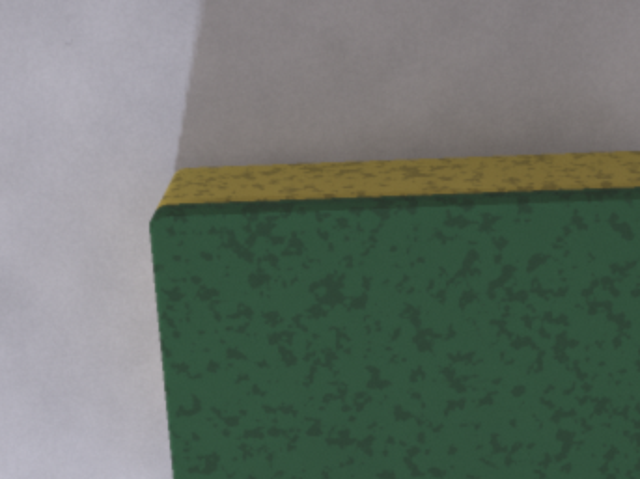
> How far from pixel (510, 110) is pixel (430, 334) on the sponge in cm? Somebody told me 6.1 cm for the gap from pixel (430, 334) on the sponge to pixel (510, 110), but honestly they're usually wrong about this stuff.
About 5.5 cm apart.
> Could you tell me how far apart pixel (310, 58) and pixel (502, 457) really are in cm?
I'd say 9.2 cm.
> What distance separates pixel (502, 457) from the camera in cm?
The depth is 19.4 cm.
